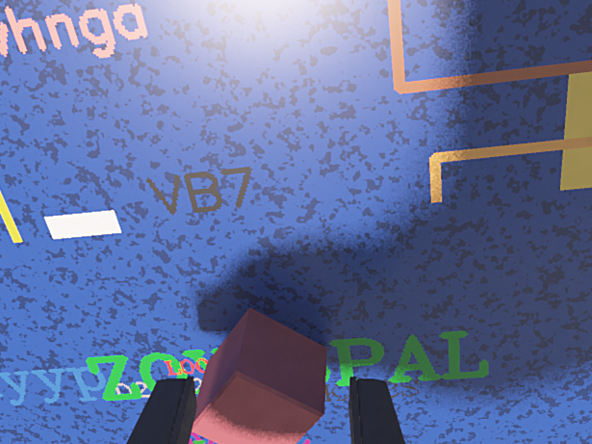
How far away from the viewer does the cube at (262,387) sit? roughly 146 mm
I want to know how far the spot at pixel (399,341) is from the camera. roughly 169 mm
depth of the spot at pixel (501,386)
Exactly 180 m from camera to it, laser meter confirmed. It looks closer to 175 mm, so I'd double-check that 180 m.
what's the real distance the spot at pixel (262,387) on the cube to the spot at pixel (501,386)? roughly 75 mm
